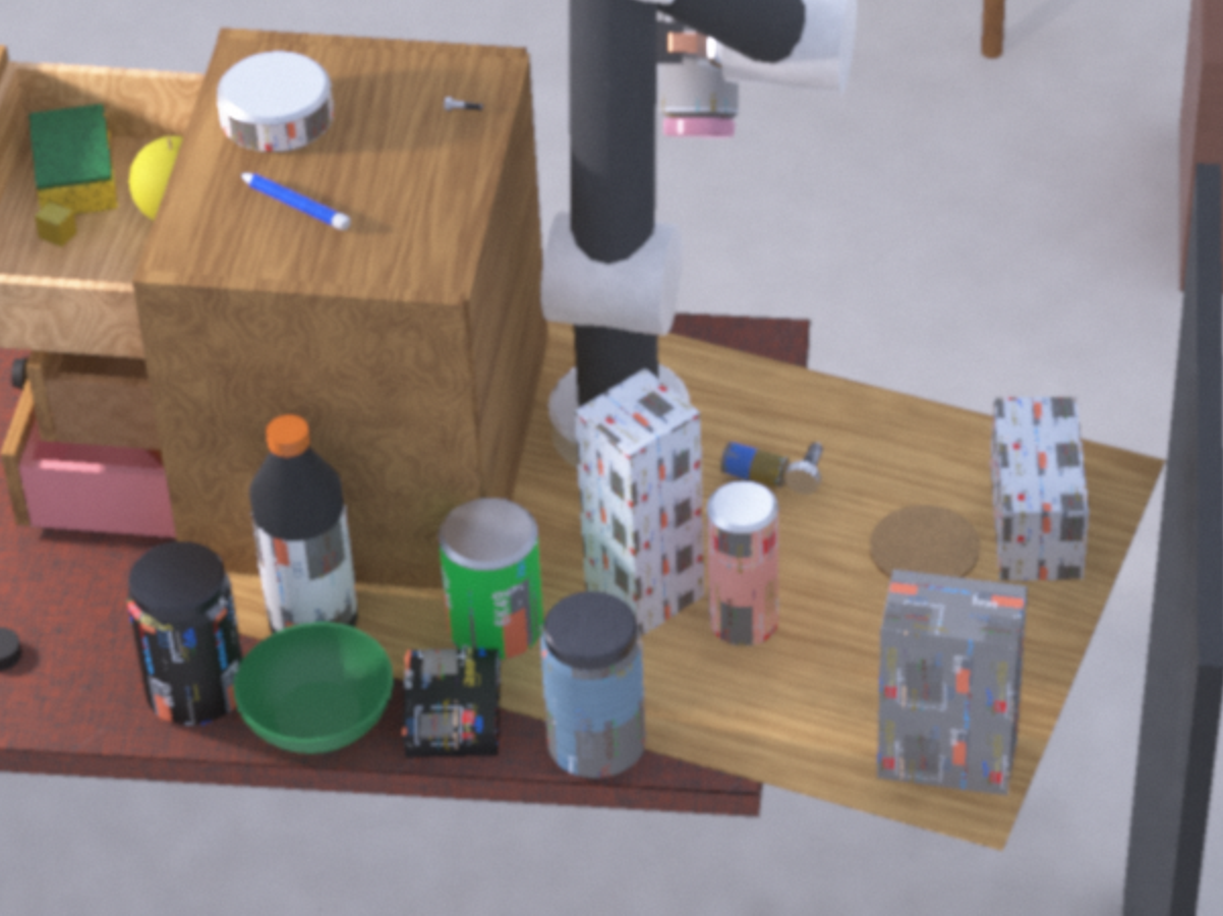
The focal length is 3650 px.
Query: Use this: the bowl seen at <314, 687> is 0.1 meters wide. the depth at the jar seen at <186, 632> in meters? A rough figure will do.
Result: 2.3 meters.
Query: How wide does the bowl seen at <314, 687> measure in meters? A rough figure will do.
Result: 0.1 meters wide.
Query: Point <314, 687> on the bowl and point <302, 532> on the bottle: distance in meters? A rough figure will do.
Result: 0.1 meters
